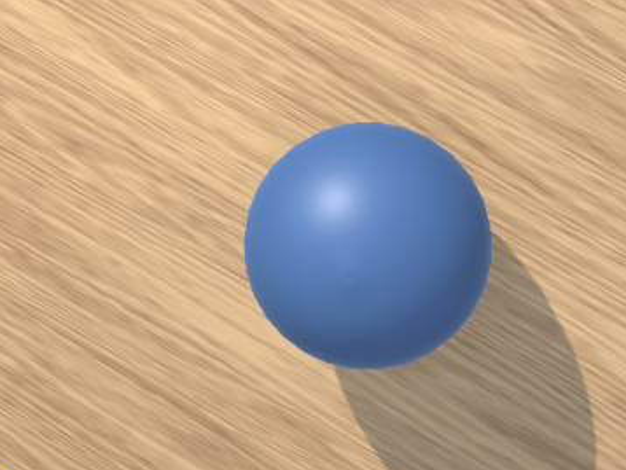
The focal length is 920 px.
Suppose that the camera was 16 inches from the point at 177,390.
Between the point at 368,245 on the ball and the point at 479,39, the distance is 4.4 inches.
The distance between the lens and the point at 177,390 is 16 inches.
